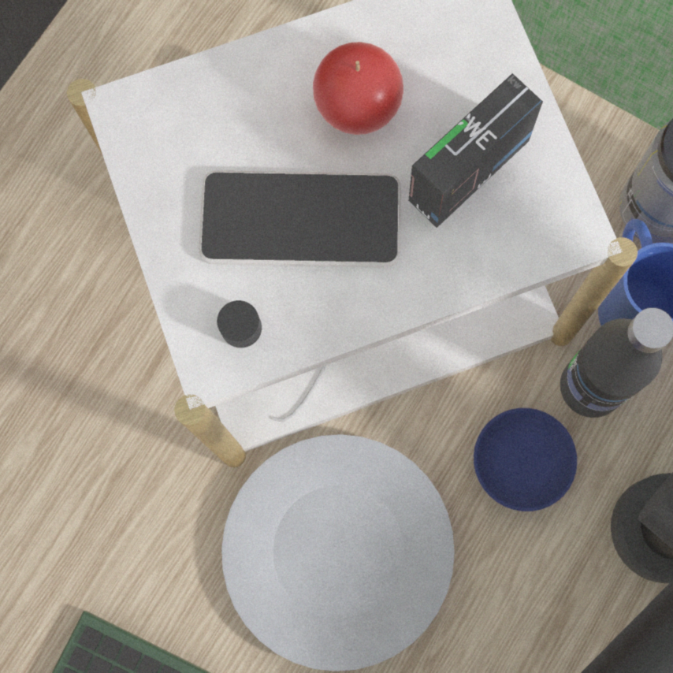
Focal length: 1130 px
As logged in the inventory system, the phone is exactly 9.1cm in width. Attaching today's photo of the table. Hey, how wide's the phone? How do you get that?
Real span ≈ 9.1 cm (as stated)
Answer: 9.1 cm
